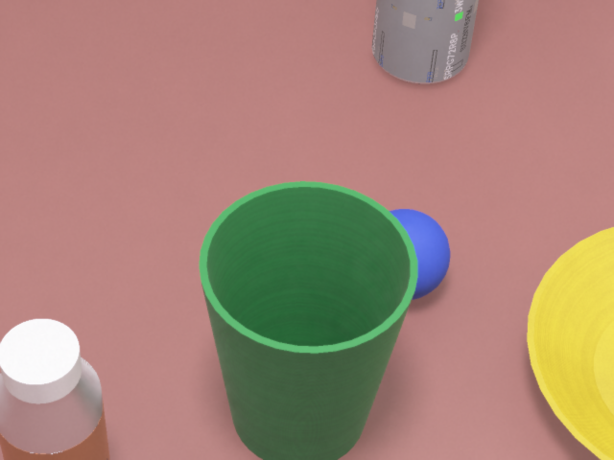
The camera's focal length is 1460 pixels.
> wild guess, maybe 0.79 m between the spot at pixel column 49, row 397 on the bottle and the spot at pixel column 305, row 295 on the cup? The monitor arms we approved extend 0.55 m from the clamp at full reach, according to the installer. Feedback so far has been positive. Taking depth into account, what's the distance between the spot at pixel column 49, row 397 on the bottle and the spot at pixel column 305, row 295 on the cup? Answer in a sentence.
That's roughly 0.135 m.
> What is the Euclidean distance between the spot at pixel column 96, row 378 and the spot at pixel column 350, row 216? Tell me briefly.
About 0.122 m.
